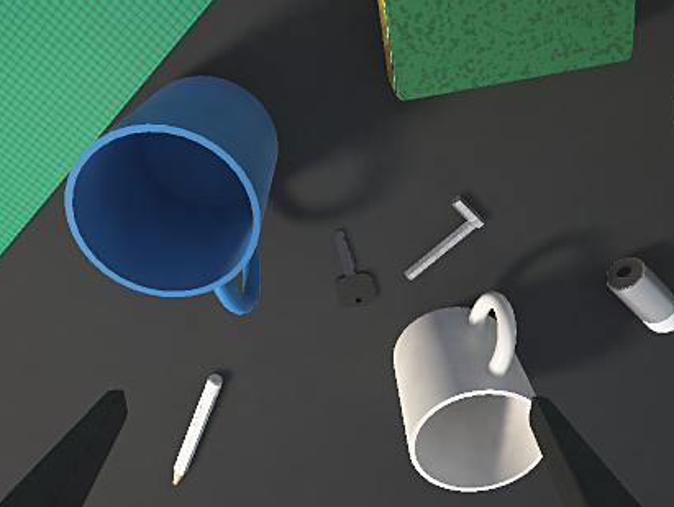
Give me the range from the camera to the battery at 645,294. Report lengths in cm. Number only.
33.1

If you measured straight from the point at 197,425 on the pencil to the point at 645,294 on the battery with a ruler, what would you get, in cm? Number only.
32

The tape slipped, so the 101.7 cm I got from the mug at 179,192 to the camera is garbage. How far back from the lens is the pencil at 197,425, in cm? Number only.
40.1

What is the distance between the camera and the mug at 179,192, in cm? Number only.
31.3

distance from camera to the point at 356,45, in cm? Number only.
27.6

